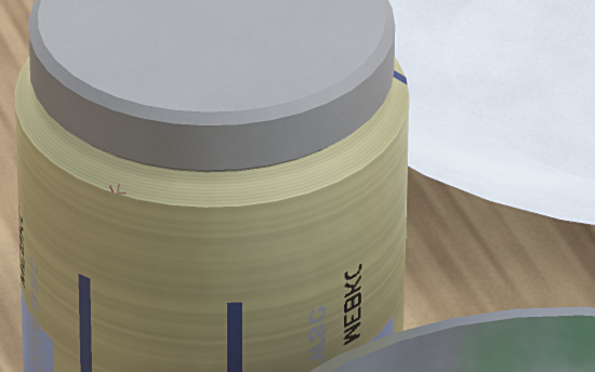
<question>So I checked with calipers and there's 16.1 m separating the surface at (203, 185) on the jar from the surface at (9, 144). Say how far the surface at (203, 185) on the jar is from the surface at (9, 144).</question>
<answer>It looks closer to 16.1 centimeters, so I'd double-check that 16.1 m.</answer>
